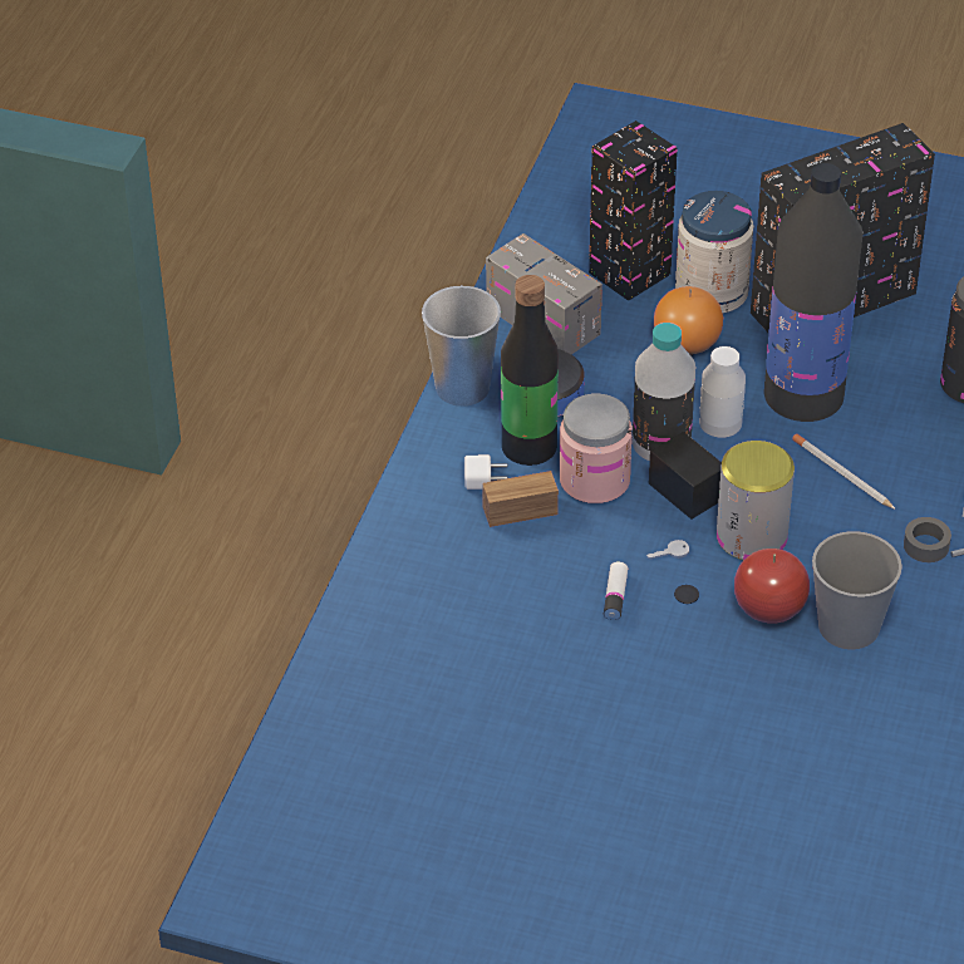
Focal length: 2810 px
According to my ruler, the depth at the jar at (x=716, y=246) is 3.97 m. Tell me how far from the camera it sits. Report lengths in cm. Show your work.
Distance = 397.0 cm (given)
There's nothing to calculate: the depth is 397.0 cm.
